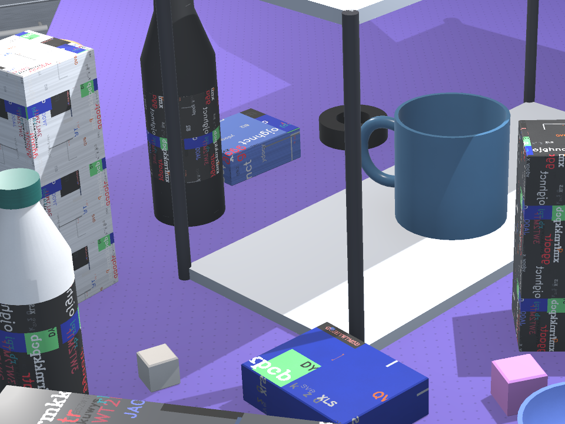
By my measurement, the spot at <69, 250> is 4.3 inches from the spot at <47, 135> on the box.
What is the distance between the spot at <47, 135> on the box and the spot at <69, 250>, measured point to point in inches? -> 4.3 inches
